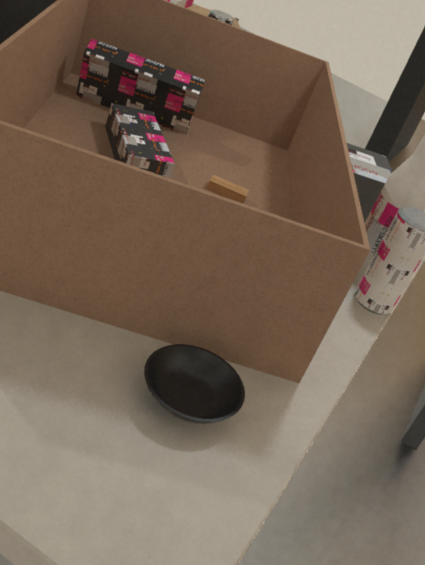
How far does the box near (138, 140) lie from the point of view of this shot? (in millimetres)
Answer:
964 mm
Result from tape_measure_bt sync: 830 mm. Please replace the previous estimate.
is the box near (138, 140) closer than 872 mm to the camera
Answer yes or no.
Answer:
yes
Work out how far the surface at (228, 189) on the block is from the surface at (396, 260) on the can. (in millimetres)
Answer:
233 mm
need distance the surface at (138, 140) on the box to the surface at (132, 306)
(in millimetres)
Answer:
297 mm
